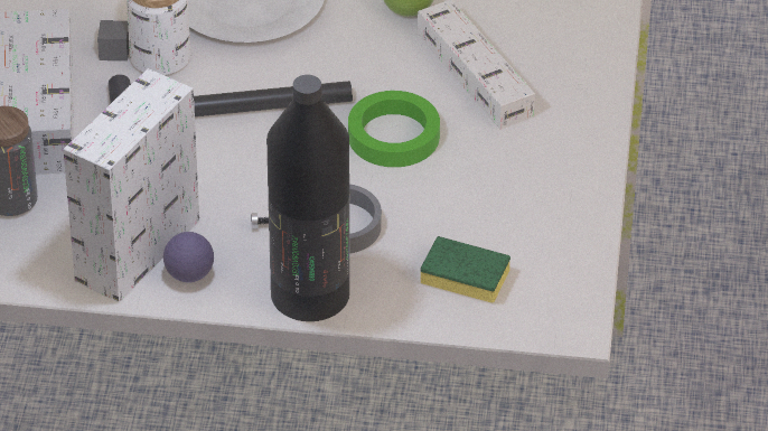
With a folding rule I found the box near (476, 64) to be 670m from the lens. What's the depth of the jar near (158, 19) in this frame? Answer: 3.55m
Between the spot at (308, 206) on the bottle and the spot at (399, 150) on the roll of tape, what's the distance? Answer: 0.31m
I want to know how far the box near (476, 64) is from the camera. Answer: 670m can't be right. It looks like about 3.57m.
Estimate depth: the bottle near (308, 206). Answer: 3.19m
